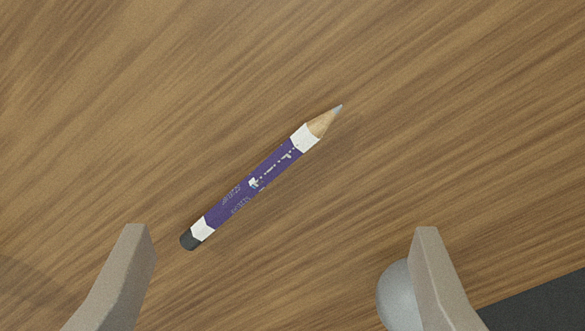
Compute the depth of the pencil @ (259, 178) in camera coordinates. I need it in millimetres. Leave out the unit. 163
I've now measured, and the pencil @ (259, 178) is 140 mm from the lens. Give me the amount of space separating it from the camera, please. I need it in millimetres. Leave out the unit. 140
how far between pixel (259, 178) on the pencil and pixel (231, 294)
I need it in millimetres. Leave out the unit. 78
